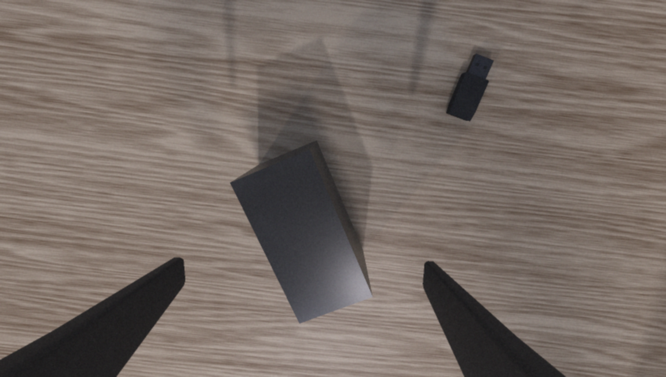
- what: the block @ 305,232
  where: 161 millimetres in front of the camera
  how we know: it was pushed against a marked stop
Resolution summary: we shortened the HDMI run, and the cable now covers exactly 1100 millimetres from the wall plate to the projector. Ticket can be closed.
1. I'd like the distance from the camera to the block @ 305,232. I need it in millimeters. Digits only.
161
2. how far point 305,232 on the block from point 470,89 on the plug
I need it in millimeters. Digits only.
132
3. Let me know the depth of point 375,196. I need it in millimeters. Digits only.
218
